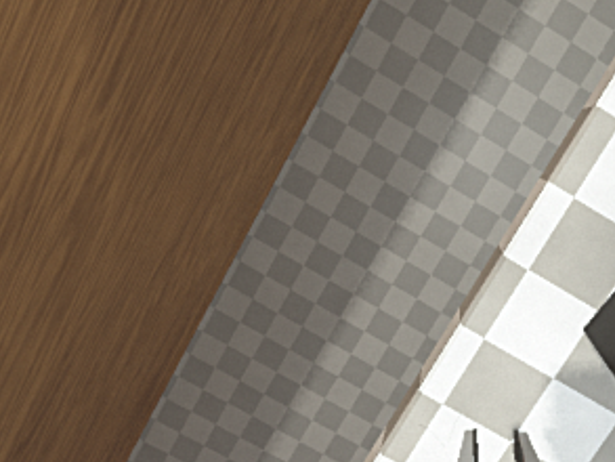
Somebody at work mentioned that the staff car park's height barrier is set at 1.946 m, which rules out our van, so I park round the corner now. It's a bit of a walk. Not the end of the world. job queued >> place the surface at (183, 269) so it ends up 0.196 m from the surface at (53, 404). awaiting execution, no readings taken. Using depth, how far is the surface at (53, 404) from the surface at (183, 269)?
0.256 m
